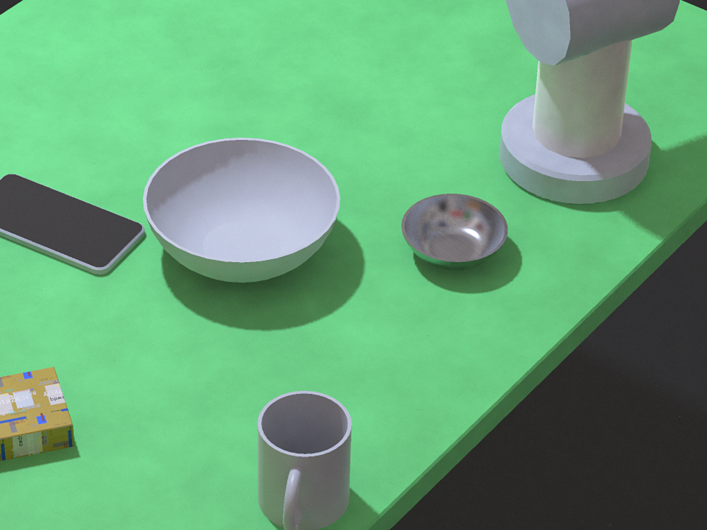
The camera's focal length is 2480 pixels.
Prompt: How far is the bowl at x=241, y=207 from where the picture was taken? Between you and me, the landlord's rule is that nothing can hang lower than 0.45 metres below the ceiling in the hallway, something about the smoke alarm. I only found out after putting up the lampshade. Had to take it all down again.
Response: About 2.29 metres

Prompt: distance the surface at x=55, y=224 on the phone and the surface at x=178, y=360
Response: About 0.21 metres

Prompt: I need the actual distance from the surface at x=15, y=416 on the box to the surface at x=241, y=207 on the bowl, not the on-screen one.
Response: About 0.35 metres

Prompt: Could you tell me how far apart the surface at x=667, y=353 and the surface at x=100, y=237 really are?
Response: About 1.38 metres

